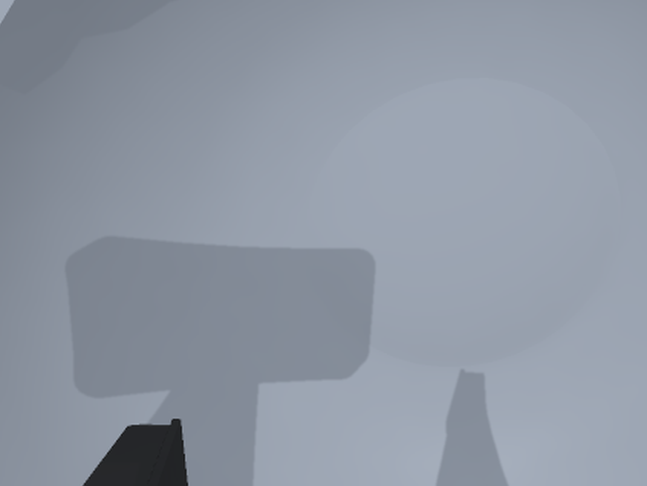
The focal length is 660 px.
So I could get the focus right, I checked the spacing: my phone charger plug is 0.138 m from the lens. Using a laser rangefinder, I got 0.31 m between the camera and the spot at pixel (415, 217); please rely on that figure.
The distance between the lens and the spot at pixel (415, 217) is 0.31 m.
